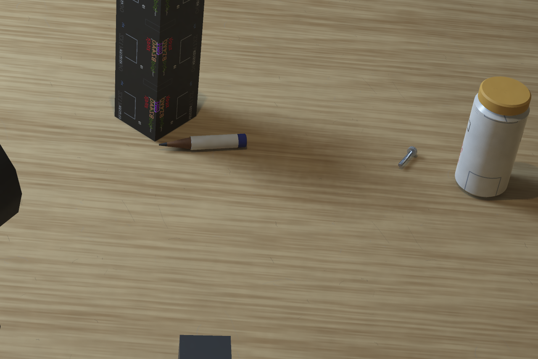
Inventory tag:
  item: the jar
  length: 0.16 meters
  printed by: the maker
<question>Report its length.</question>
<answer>0.16 meters</answer>
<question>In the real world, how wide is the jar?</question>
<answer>0.07 meters</answer>
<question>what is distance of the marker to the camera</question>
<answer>1.55 meters</answer>
